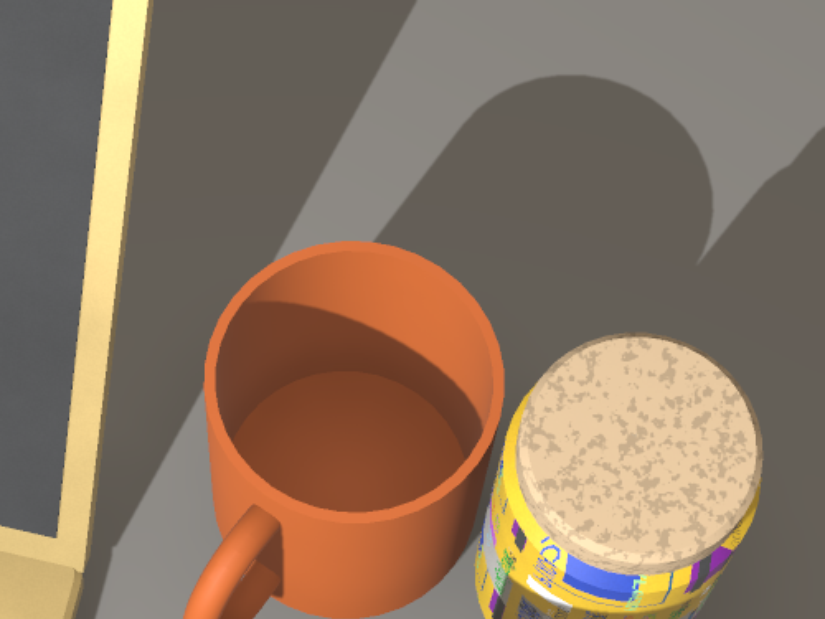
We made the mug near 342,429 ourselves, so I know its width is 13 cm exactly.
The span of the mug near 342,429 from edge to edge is 13 cm.
